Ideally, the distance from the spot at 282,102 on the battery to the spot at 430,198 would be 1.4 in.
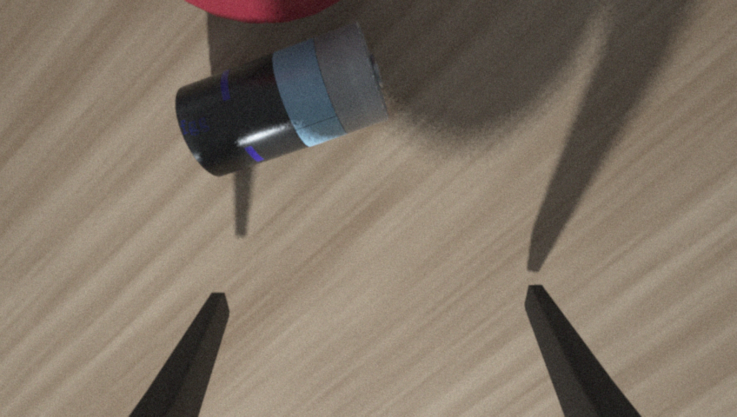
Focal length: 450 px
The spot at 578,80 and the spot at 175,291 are 5.5 in apart.
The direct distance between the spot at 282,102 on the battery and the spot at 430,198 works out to 2.1 in.
